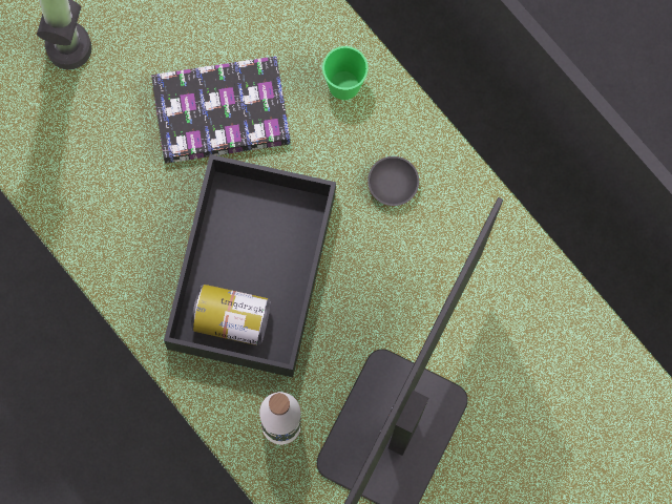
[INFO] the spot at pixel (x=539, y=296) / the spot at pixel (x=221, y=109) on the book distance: 0.58 metres.
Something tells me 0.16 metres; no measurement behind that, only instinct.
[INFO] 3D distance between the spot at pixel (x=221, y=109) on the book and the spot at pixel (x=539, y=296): 0.58 metres.
